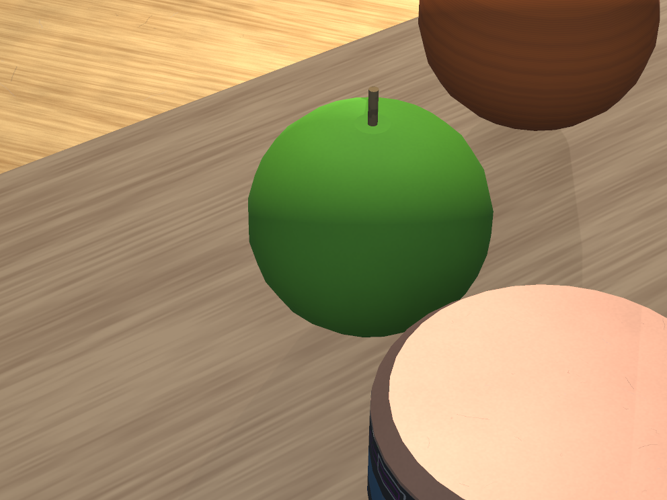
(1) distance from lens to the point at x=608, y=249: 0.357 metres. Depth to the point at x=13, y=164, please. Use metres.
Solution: 0.857
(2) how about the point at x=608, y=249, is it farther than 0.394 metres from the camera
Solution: no
